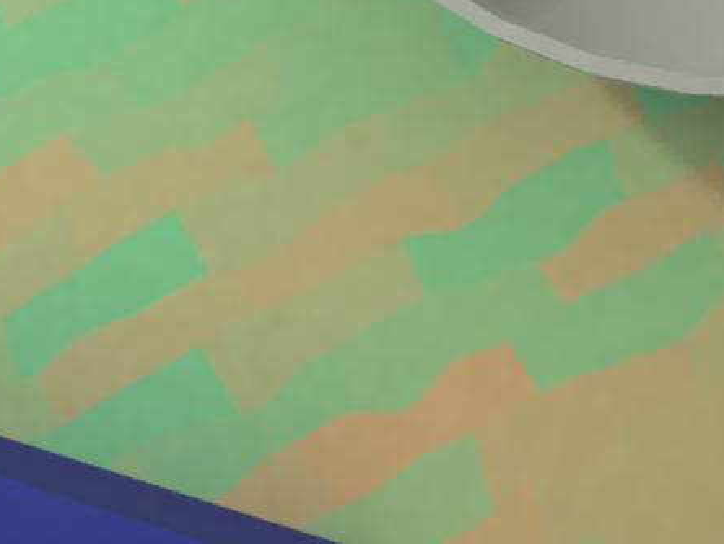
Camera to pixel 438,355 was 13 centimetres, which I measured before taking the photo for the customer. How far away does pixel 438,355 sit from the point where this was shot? 13 centimetres
